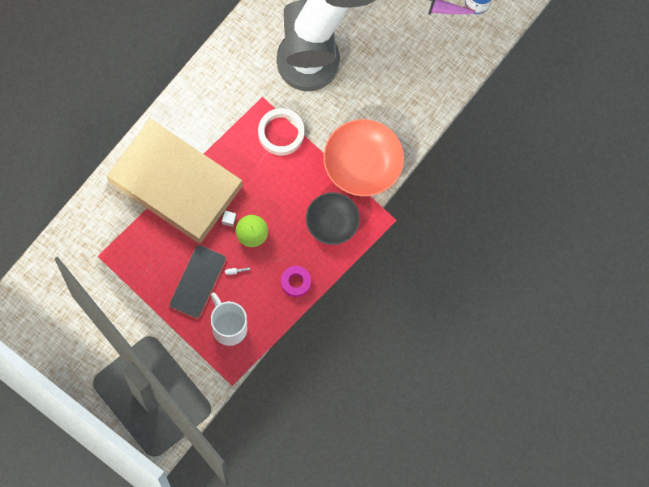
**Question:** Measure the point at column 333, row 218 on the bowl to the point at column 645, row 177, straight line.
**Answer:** ~1.09 m

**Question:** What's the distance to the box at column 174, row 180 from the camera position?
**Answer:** ~3.9 m

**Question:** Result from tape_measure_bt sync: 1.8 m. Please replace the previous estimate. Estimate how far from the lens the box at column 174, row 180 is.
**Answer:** 1.8 m

